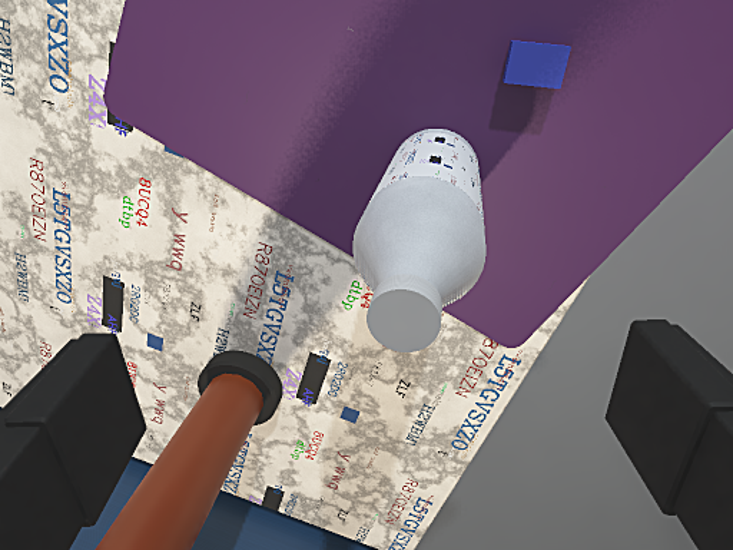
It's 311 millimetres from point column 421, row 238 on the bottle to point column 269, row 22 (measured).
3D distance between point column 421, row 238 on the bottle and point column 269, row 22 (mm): 311
